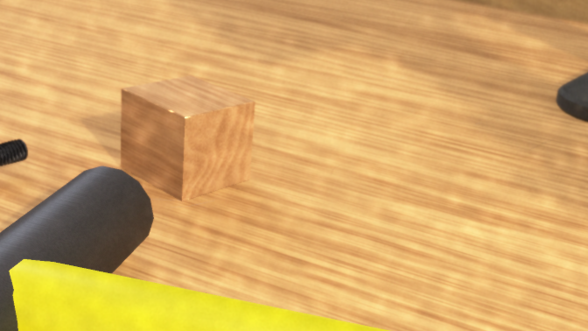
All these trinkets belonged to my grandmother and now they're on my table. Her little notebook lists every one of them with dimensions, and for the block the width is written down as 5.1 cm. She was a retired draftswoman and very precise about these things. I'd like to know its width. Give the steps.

Actual size = 5.1 cm (from the question)
So the width is 5.1 cm.
